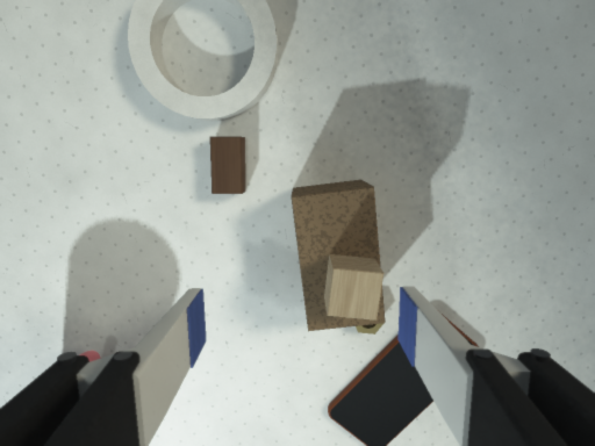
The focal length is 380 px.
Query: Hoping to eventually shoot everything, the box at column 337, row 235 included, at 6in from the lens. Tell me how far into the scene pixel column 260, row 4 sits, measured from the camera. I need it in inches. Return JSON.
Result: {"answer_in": 11}
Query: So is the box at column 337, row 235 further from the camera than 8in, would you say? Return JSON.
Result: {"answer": true}
